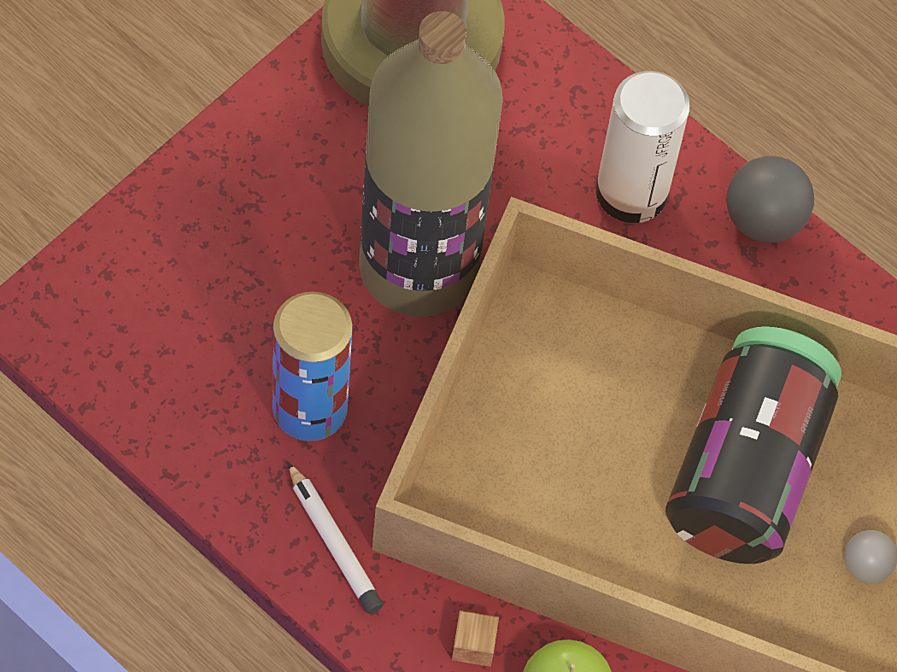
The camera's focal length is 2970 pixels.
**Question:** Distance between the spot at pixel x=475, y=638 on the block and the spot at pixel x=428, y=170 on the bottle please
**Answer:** 0.32 m

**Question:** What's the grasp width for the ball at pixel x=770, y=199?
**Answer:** 0.06 m

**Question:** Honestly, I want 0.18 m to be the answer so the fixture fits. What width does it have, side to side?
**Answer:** 0.06 m

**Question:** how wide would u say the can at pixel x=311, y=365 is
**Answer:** 0.05 m

